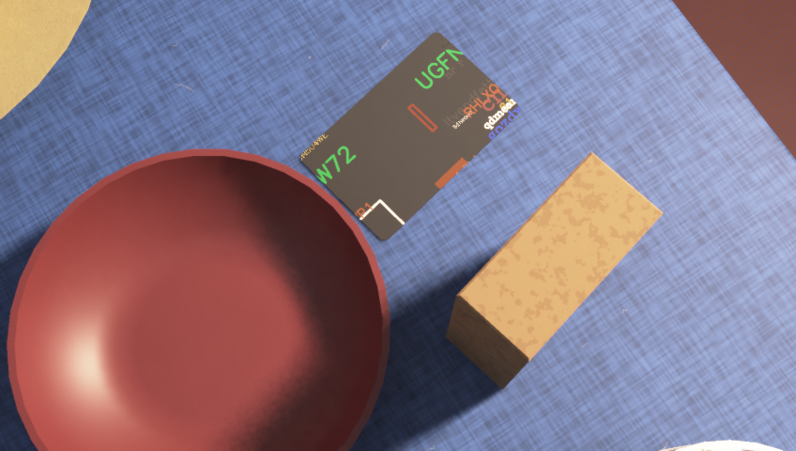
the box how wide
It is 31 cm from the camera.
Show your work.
Distance from the camera ≈ 31.0 cm (given)
Edge pixels: (512, 236), (582, 301)
Span in pixels = √((582 - 512)² + (301 - 236)²) = 96 px
Focal length ≈ 1050 px
Real span = distance from the camera × span in pixels / focal length = 31.0 × 96 / 1050 = 2.8 cm
